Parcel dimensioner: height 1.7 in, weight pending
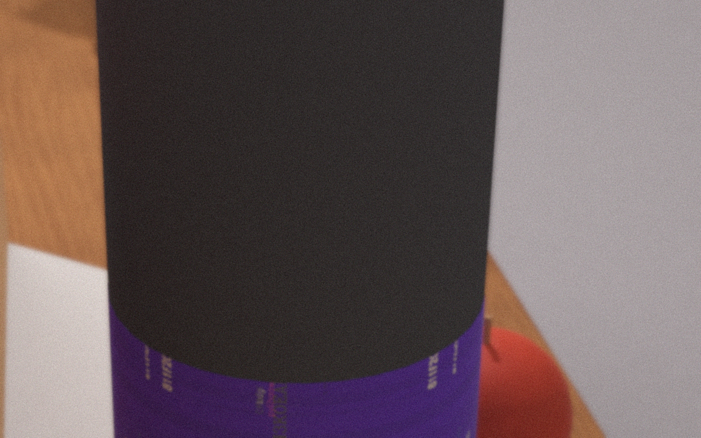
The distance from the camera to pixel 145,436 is 16.2 in.
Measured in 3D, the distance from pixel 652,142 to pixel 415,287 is 85.4 in.
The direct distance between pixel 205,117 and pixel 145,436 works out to 3.4 in.
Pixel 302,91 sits 14 in from the camera.
